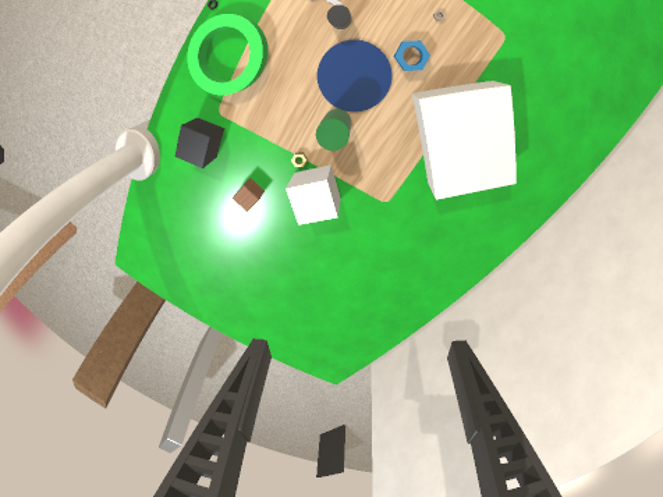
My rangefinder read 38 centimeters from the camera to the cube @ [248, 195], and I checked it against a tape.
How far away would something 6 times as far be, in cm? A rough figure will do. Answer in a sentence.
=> Going by the figure you gave, it's 228 centimeters.
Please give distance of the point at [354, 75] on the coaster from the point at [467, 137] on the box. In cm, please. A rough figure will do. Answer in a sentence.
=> I get 14 centimeters.
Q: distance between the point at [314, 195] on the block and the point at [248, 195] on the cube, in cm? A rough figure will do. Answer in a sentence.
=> It comes to 9 centimeters.
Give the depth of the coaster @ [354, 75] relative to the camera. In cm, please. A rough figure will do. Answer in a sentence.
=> The depth is 30 centimeters.
